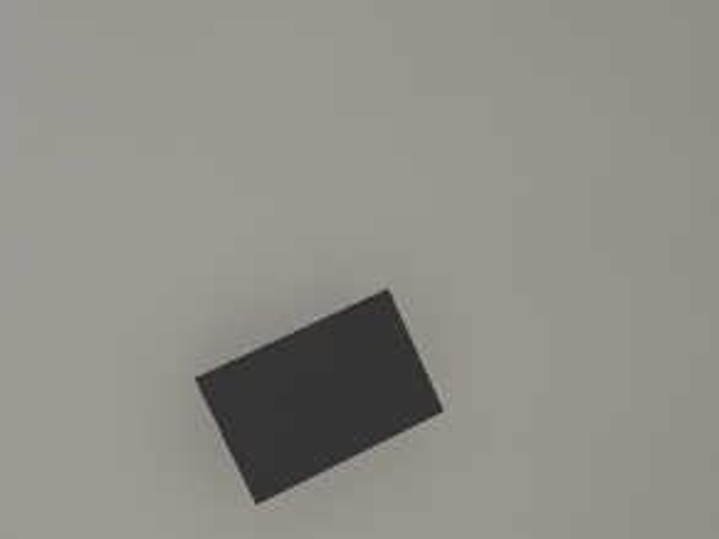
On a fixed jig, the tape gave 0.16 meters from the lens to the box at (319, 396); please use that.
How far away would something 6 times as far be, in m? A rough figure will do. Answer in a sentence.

Going by the figure you gave, it's 0.96 meters.

